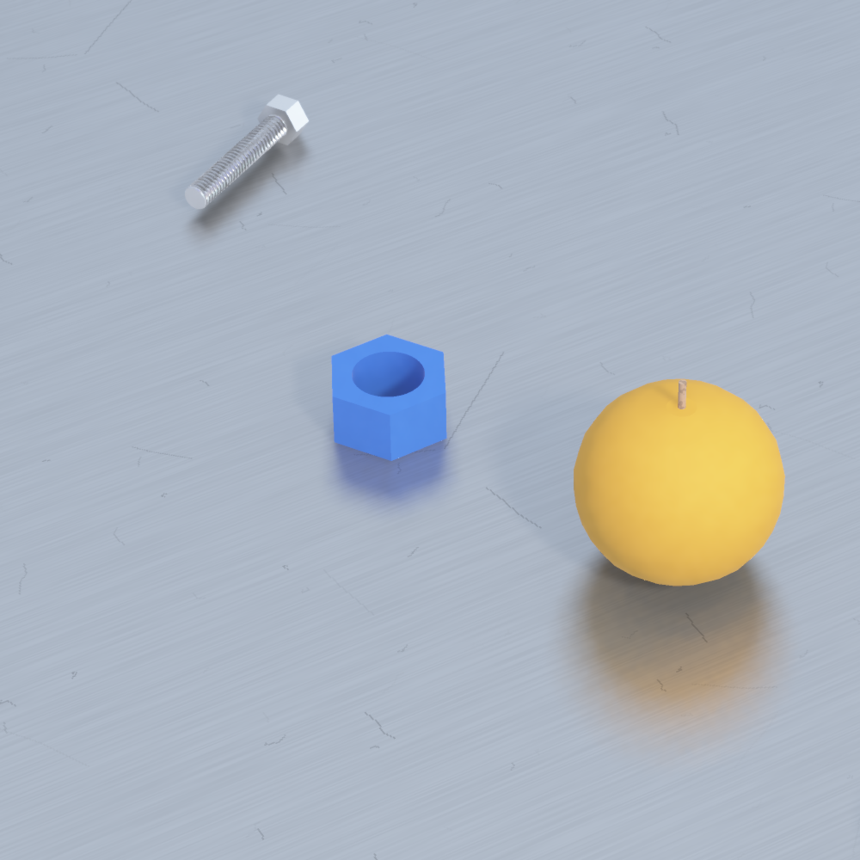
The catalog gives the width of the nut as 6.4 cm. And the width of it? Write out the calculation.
Actual size = 6.4 cm (given)
Answer: 6.4 cm
